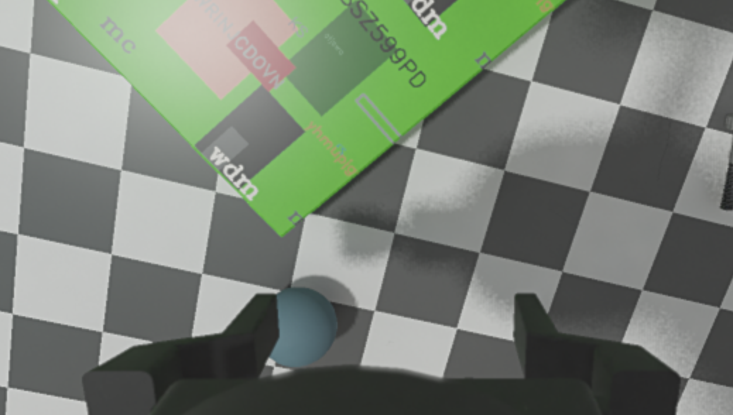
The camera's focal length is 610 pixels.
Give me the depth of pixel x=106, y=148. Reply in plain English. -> Close to 23 centimeters.
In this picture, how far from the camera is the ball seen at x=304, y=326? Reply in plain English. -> Maybe 21.6 centimeters.
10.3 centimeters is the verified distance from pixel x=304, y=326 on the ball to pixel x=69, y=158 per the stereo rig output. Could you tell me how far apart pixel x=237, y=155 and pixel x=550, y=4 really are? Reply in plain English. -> Straight line: 10.8 centimeters.
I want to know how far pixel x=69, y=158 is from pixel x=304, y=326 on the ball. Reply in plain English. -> Straight line: 10.3 centimeters.
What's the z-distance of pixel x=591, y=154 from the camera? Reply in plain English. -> 21.6 centimeters from the camera.
